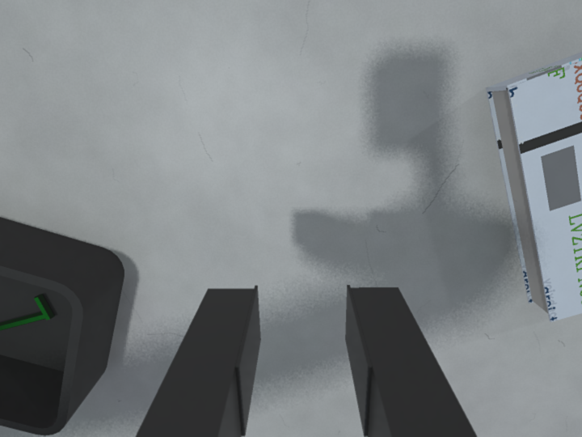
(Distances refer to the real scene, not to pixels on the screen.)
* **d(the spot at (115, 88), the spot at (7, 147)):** 6.9 cm
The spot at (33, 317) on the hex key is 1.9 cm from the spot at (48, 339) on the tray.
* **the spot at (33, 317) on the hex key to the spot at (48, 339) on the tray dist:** 1.9 cm
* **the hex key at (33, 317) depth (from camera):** 20.5 cm
